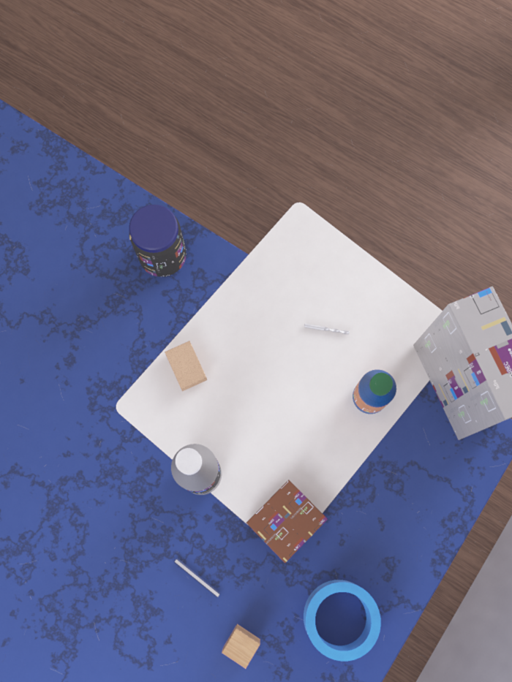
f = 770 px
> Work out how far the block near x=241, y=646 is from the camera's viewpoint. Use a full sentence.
The camera is separated from the block near x=241, y=646 by 102 cm.
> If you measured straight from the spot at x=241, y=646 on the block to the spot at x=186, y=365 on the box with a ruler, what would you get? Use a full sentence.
A straight line from the spot at x=241, y=646 on the block to the spot at x=186, y=365 on the box would be 40 cm long.
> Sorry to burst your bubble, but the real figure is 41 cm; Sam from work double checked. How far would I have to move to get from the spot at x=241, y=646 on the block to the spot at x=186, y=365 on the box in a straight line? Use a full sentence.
The segment joining the spot at x=241, y=646 on the block and the spot at x=186, y=365 on the box has a length of 41 cm.
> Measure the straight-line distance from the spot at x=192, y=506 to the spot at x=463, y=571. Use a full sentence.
In the real scene, the spot at x=192, y=506 and the spot at x=463, y=571 are separated by 88.7 cm, point to point.
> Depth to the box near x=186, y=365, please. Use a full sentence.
In camera coordinates, the box near x=186, y=365 has a depth of 116.9 cm.
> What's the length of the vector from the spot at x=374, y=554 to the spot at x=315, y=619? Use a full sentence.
The straight-line distance between the spot at x=374, y=554 and the spot at x=315, y=619 is 12.7 cm.
